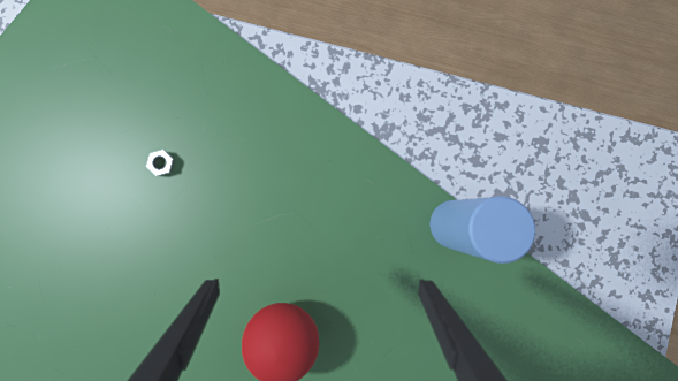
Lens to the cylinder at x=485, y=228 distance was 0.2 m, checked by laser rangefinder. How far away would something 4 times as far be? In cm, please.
80 cm
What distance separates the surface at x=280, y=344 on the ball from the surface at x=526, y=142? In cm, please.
23.1 cm
